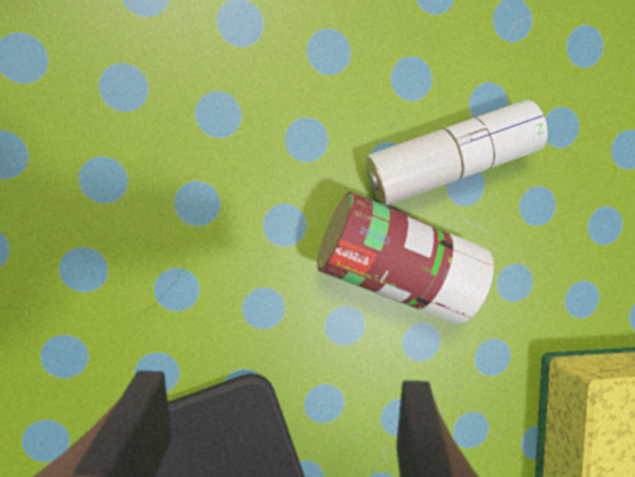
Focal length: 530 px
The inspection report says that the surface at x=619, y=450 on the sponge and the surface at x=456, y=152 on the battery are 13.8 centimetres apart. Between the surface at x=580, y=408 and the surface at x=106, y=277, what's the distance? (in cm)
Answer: 19.7cm
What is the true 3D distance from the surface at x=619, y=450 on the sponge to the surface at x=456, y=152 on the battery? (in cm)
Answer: 13.8cm
